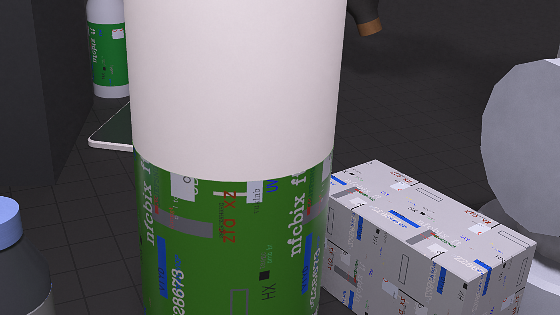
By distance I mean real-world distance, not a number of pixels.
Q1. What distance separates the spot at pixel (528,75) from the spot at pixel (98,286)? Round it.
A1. I get 31 cm.

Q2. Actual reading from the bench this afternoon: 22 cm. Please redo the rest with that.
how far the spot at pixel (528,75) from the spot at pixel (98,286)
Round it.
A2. I get 22 cm.

